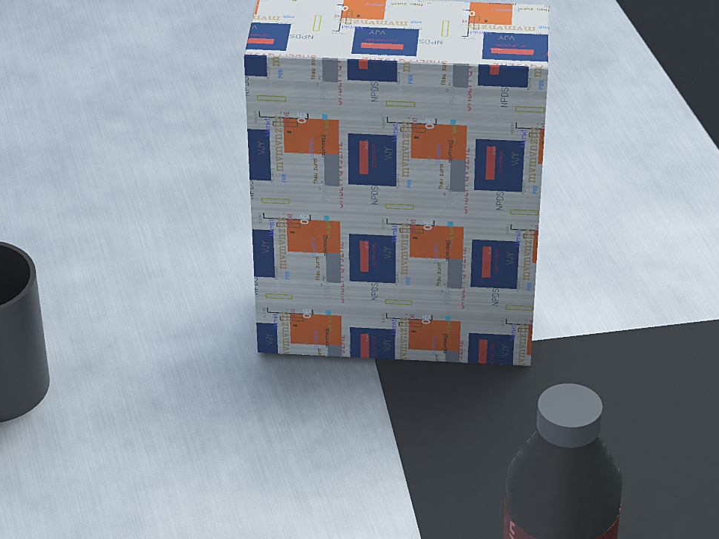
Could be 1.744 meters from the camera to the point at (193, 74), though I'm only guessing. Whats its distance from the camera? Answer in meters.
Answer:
1.498
